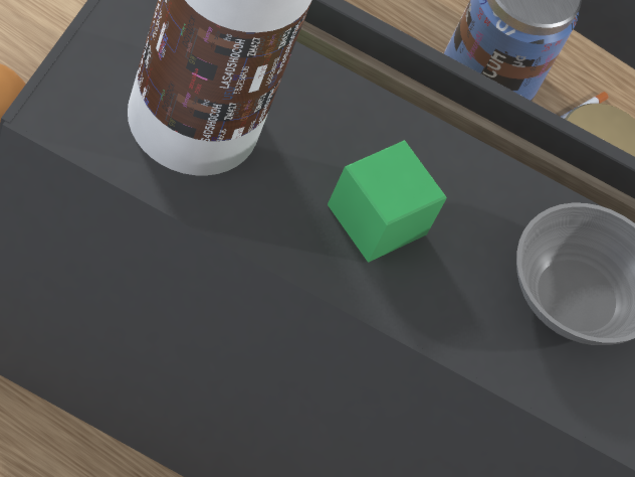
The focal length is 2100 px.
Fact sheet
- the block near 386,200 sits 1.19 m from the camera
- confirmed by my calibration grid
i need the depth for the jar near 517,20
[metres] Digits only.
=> 1.56
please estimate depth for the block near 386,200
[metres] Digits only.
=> 1.19
